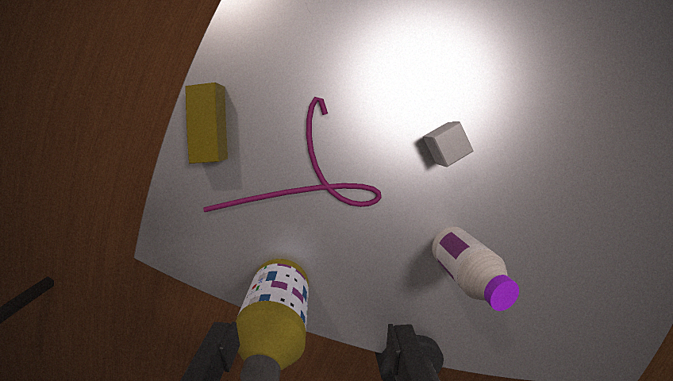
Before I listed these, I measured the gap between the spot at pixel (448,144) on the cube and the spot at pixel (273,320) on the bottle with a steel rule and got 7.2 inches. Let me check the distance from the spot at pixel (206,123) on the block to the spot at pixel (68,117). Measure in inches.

44.4 inches.

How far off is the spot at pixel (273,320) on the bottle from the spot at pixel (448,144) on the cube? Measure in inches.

7.2 inches.

